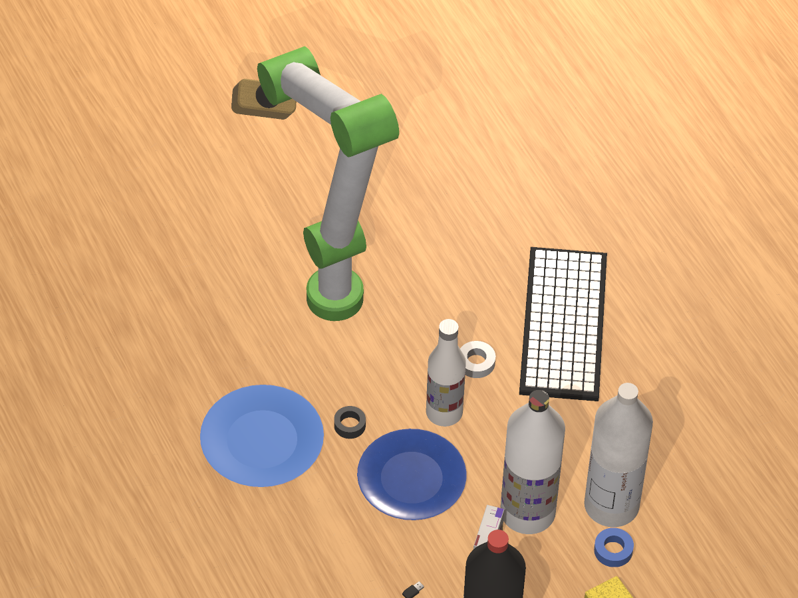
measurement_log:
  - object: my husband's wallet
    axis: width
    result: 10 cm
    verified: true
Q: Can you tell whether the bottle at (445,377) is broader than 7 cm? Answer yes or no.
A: no
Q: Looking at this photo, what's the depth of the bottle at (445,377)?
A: The camera sees the bottle at (445,377) at a depth of 430 cm.
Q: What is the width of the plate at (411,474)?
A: Edge to edge, the plate at (411,474) spans 17 cm.
